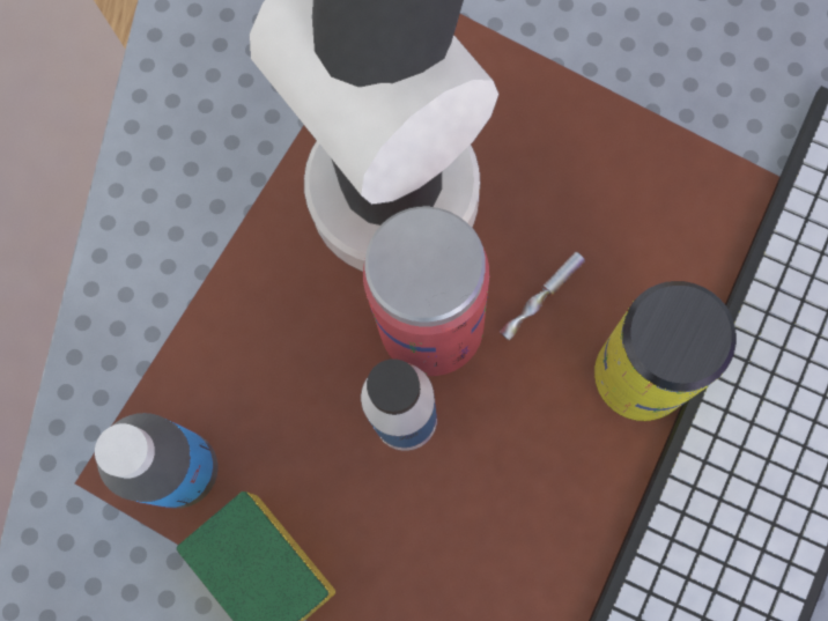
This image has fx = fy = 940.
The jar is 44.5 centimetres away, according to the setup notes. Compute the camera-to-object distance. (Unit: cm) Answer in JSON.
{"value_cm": 44.5}
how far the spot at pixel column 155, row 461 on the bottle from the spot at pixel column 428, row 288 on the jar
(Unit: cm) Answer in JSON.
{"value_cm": 16.3}
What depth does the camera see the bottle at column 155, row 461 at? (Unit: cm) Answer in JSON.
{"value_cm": 47.2}
